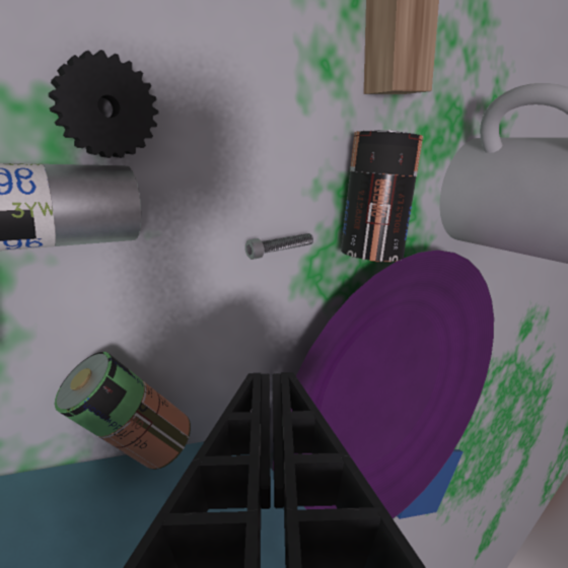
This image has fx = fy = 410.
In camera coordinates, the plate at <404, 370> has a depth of 11.4 inches.
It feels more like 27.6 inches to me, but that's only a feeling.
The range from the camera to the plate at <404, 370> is 11.4 inches.
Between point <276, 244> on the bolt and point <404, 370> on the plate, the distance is 6.1 inches.
